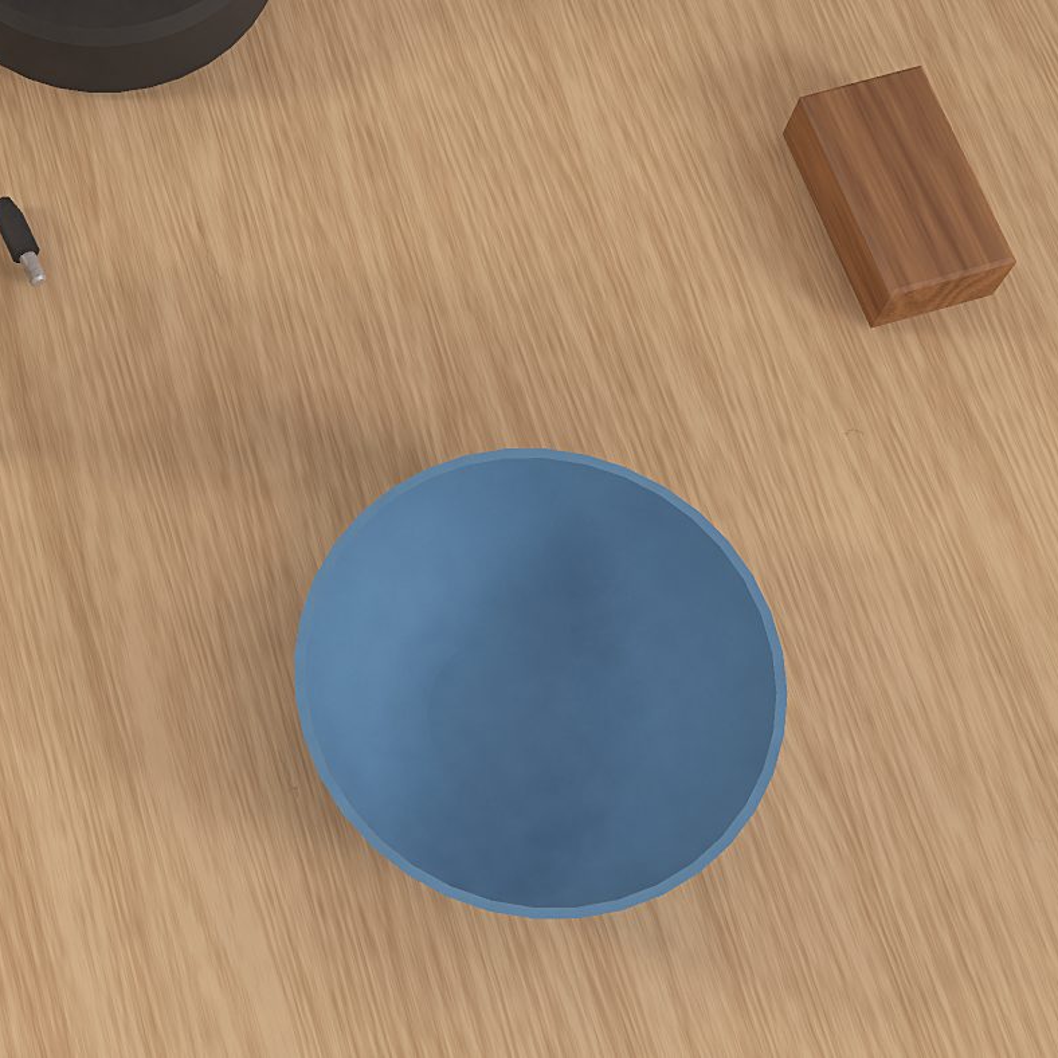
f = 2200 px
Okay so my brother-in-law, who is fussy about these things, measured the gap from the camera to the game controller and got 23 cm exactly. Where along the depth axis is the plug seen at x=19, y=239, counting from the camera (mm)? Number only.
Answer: 698
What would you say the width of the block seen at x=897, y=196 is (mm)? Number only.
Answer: 47
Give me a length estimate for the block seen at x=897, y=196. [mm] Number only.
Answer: 78
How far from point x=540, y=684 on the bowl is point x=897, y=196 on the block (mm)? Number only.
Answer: 194
